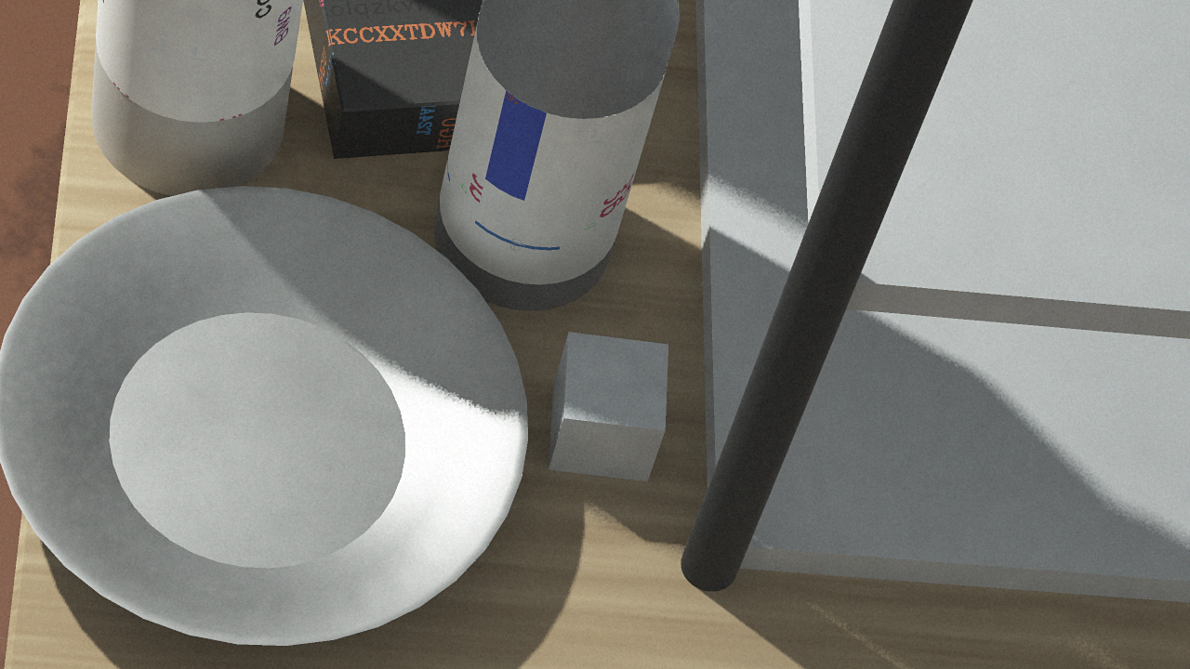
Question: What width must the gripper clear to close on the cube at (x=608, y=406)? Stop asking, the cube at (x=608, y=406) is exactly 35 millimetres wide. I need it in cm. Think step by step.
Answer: True size ≈ 3.5 cm (given)
So the width is 3.5 cm.
